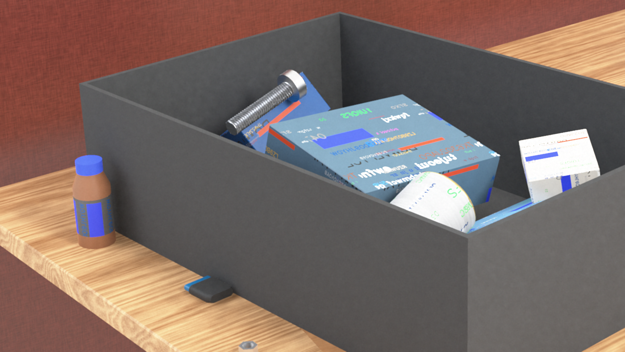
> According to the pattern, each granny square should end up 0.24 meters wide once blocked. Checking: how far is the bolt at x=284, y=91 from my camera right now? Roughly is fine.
1.6 meters
